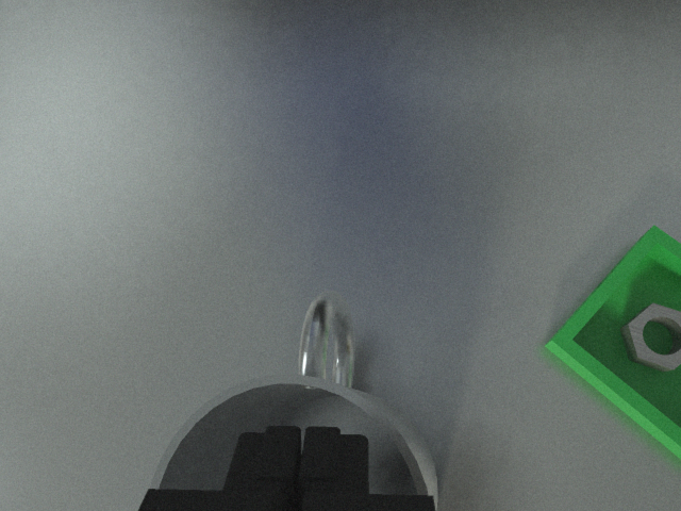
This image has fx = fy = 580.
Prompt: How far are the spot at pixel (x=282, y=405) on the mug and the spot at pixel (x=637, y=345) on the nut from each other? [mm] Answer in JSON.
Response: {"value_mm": 158}

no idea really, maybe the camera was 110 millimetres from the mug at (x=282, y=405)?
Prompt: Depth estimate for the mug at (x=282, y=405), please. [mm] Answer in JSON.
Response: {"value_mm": 252}

